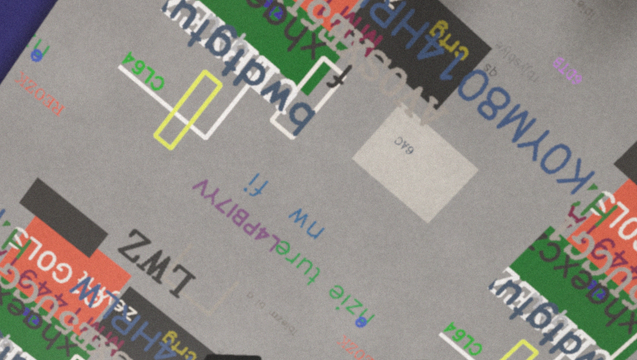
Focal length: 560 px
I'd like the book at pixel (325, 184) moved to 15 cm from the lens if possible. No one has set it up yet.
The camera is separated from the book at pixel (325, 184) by 10.6 cm.
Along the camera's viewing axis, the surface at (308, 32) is 10.1 cm out.
